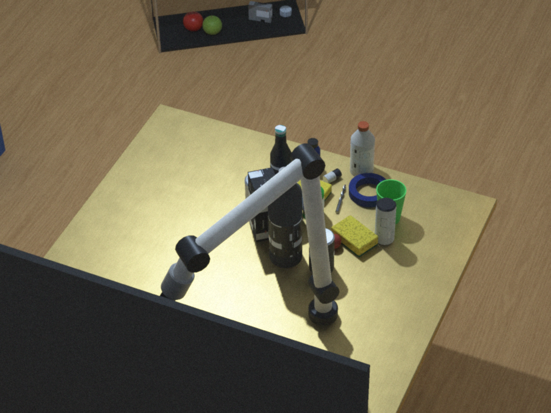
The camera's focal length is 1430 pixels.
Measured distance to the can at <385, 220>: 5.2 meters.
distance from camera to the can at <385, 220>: 5.2 meters
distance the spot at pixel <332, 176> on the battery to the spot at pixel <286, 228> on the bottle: 0.5 meters
